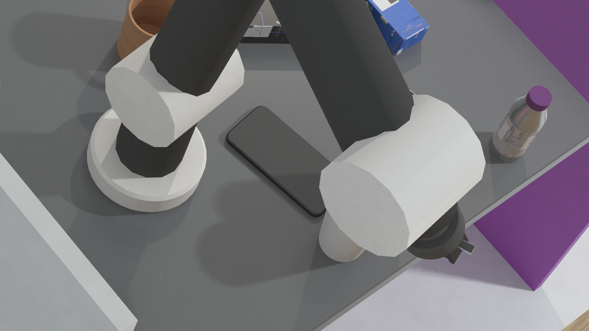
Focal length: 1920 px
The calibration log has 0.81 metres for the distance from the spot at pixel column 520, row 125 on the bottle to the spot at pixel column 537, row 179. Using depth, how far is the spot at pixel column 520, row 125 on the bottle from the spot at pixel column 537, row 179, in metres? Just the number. 0.81
